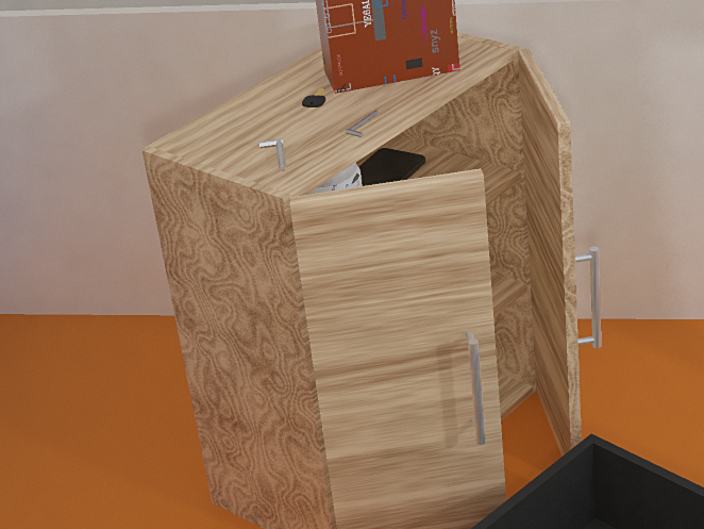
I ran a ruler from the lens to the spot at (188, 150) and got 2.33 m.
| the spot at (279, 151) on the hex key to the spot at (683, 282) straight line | 1.02 m. |
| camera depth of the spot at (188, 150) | 2.33 m. |
